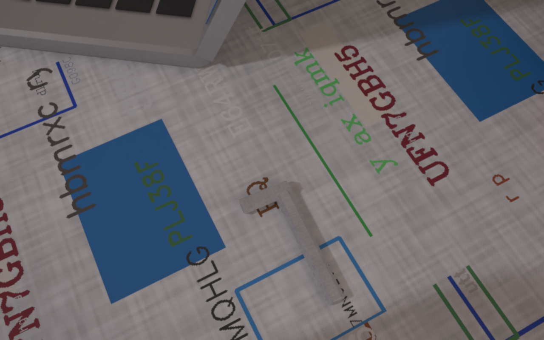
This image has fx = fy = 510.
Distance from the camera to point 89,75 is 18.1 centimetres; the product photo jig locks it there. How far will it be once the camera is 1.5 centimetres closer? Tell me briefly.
That would be 16.6 centimetres.

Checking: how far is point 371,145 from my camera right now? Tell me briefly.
16.6 centimetres.

